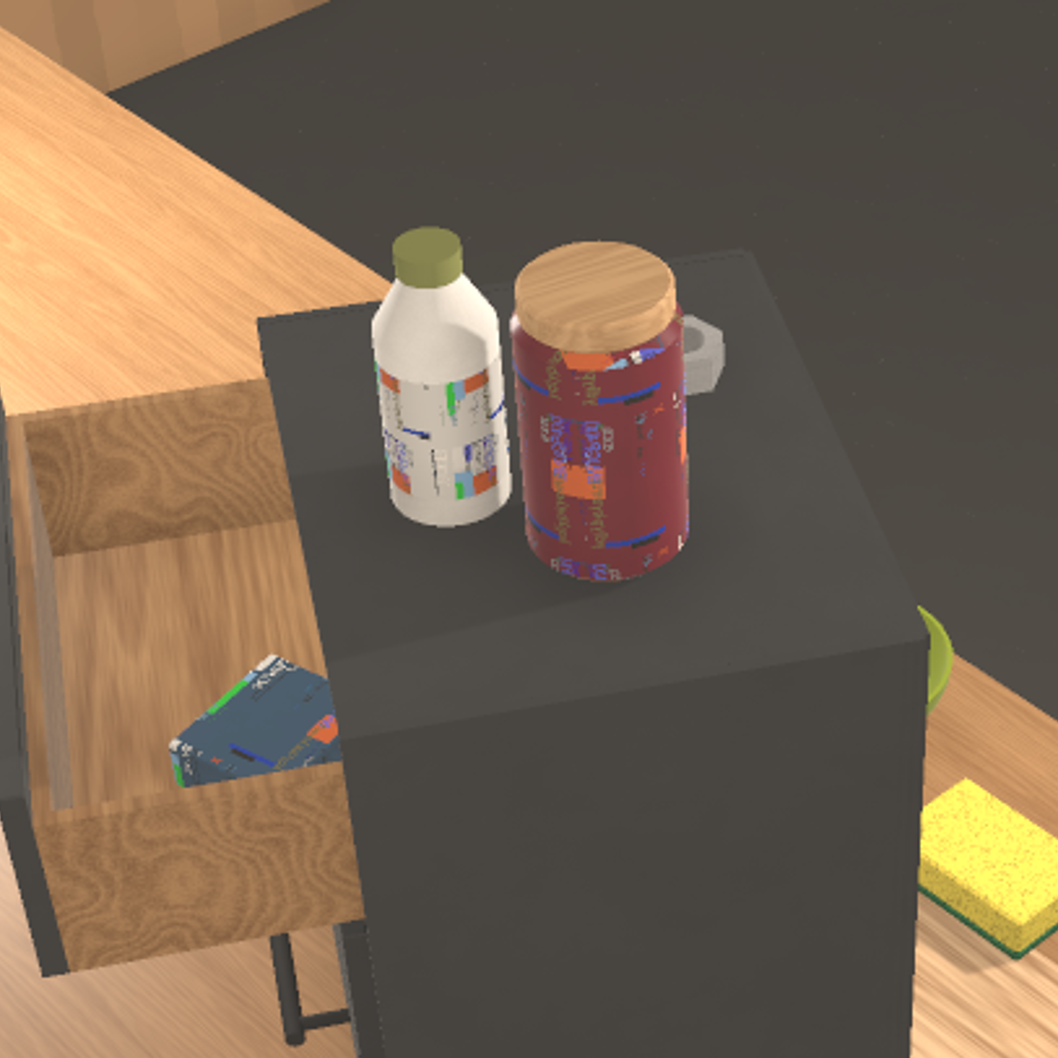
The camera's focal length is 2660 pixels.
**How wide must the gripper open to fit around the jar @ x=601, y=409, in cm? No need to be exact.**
7cm

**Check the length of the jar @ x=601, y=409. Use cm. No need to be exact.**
15cm

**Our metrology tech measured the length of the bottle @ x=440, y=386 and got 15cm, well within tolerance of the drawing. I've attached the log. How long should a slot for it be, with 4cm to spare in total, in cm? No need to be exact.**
19cm

